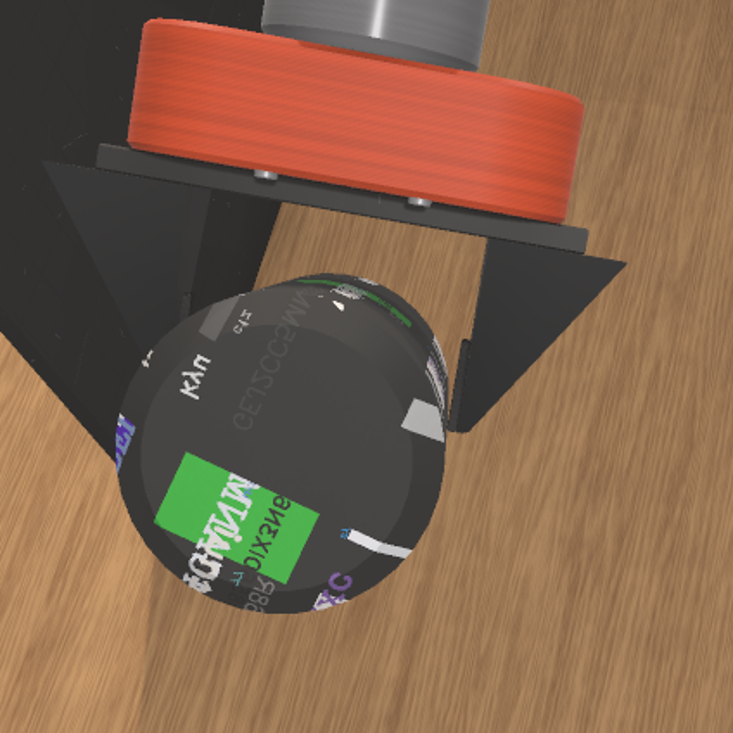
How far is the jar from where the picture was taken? ~28.4 centimeters
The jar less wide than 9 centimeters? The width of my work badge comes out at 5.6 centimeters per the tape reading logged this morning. Yes
